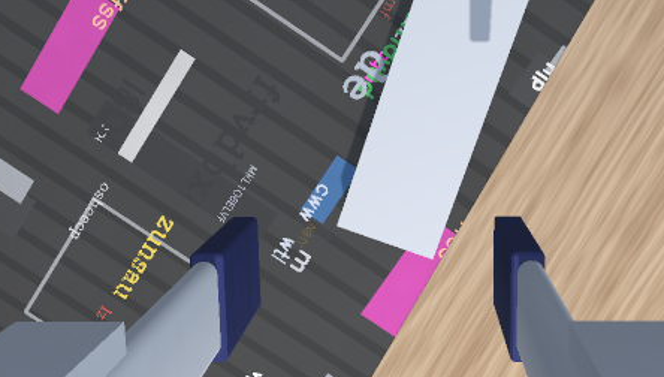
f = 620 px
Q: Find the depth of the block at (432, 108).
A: Approximately 236 mm
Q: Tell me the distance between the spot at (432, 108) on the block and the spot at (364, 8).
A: Approximately 55 mm
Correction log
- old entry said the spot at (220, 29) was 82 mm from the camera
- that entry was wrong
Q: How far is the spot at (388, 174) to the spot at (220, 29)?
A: Approximately 96 mm
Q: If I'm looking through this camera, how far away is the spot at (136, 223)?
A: Approximately 295 mm
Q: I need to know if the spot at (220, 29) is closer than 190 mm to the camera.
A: No
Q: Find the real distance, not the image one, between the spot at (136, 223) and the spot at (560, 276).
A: Approximately 190 mm
